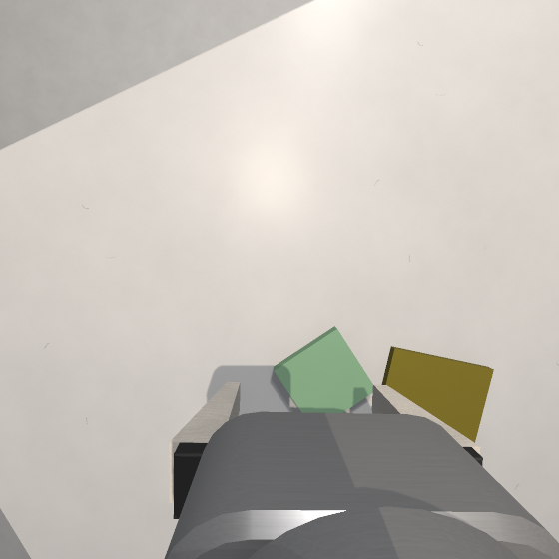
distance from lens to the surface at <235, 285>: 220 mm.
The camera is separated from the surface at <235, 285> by 220 mm.
